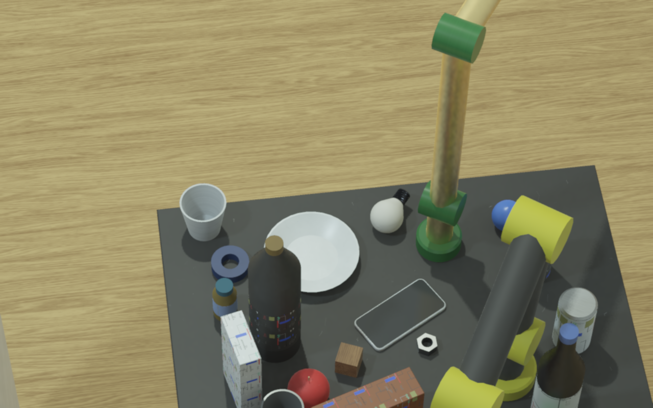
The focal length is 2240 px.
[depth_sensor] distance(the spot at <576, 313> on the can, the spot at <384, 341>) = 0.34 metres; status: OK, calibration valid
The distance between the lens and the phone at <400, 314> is 3.92 metres.
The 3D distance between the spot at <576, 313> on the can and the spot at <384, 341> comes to 0.34 metres.
